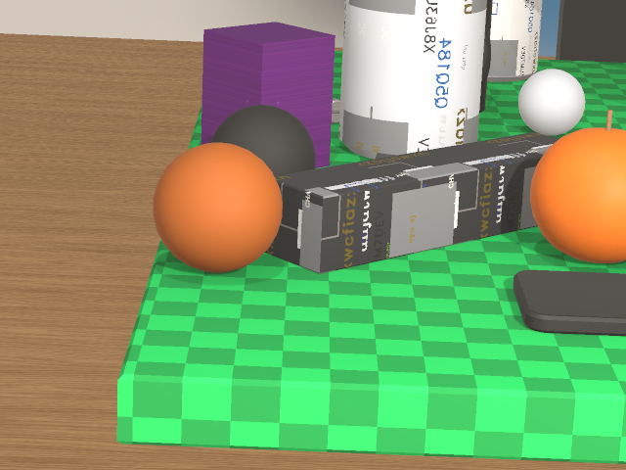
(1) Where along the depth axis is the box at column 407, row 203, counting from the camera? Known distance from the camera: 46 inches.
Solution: 46 inches
